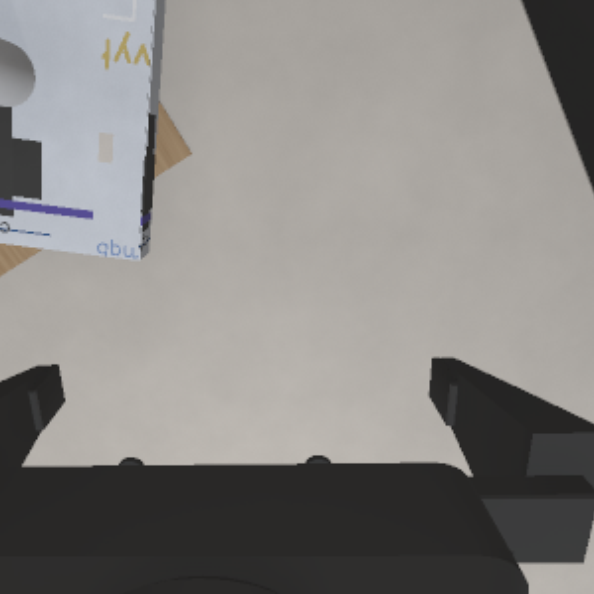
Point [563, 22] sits 67 centimeters from the camera.
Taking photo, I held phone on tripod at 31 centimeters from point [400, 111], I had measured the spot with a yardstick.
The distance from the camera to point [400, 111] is 31 centimeters.
